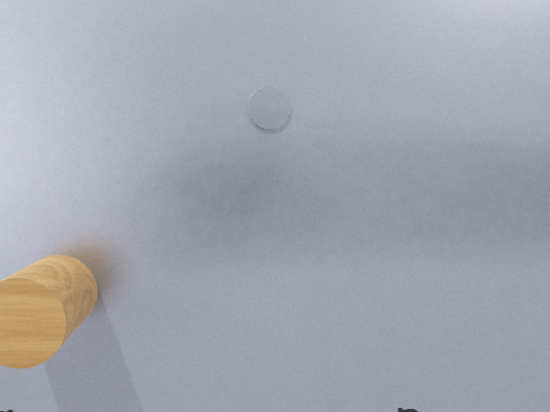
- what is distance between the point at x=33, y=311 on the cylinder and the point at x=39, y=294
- approx 0.8 centimetres
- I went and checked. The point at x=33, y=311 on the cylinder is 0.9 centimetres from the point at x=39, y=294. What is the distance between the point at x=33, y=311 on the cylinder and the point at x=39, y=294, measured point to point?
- It's 0.9 centimetres, as stated.
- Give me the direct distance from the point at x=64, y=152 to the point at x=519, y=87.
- Straight line: 26.9 centimetres.
